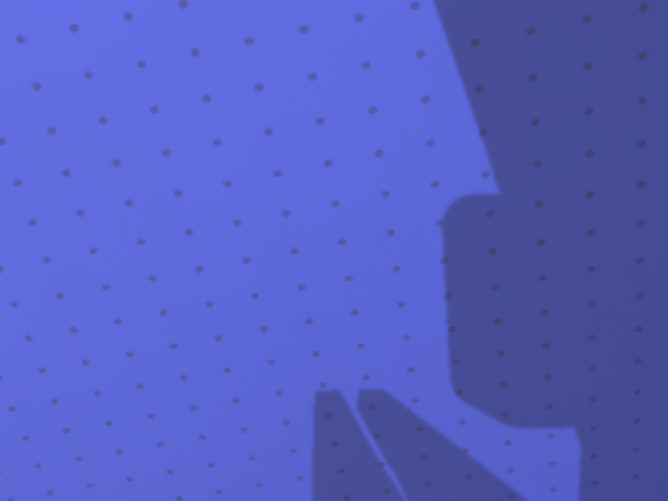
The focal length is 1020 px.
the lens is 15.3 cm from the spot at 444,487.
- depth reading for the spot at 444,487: 15.3 cm
